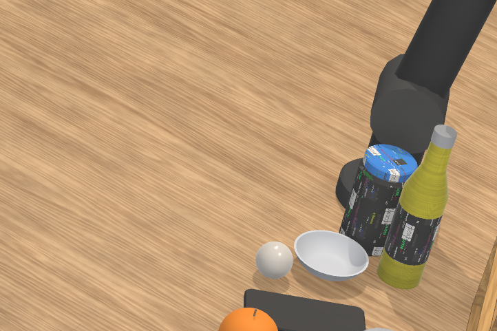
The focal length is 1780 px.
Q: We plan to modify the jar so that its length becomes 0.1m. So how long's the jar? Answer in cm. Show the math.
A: Distance ≈ 236.1 cm
Endpoints: (356, 242), (395, 146)
Apparent span = √((395 − 356)² + (242 − 146)²) = 104 px
Actual span = distance × apparent span / focal length = 236.1 × 104 / 1780 = 13.8 cm
